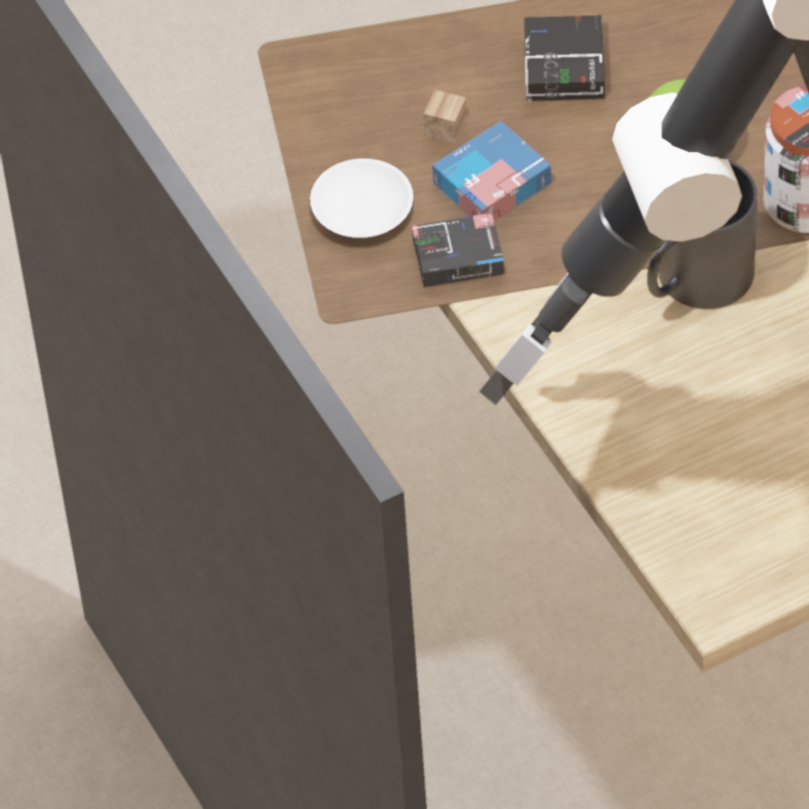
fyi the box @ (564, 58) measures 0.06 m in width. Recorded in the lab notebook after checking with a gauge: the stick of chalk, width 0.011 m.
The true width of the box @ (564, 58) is 0.06 m.
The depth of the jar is 3.17 m.
